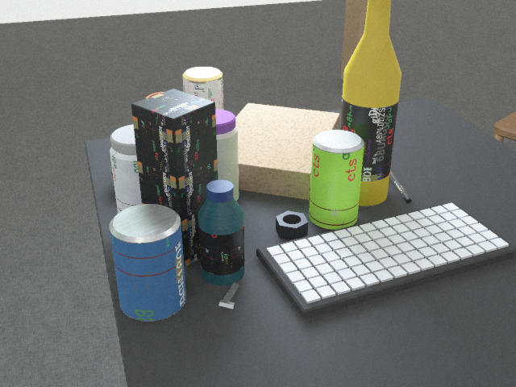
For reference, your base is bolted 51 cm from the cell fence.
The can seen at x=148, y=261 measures 7 cm across.
